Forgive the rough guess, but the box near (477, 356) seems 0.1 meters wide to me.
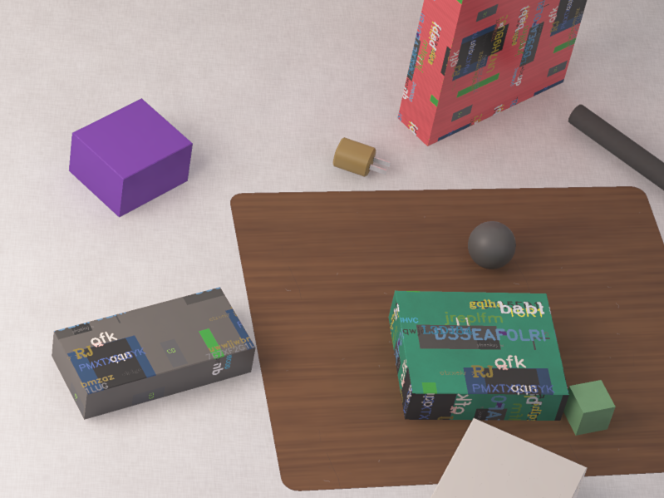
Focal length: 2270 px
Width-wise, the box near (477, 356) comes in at 0.16 meters.
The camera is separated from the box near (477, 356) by 2.18 meters.
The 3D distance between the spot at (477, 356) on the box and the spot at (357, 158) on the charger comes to 0.3 meters.
